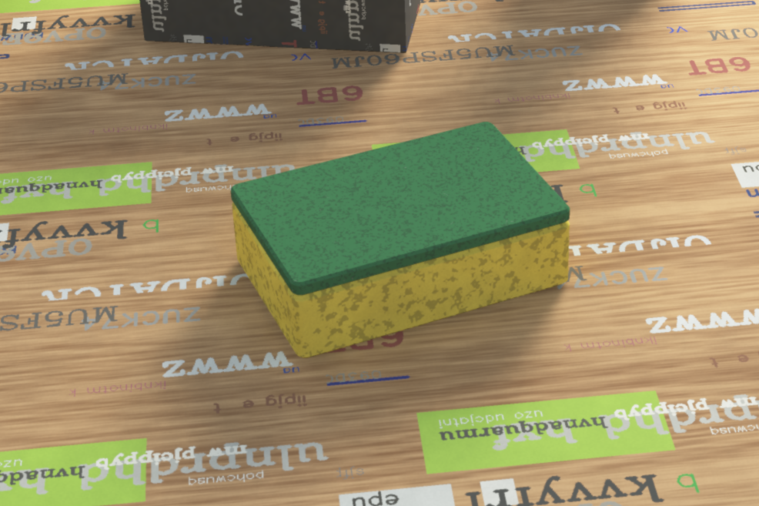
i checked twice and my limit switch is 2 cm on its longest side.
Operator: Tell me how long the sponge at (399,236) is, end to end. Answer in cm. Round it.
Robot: 12 cm.
